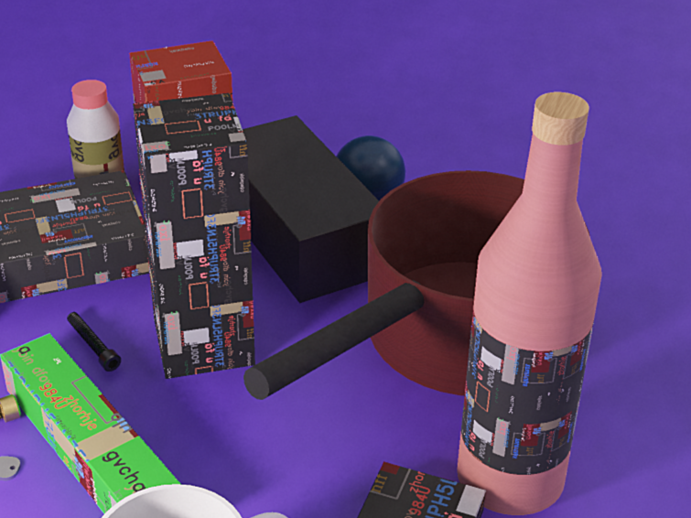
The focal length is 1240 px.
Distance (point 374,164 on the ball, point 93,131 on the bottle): 25.1 centimetres
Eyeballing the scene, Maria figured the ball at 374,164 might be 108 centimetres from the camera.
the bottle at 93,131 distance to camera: 109.6 centimetres
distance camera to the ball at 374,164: 109 centimetres
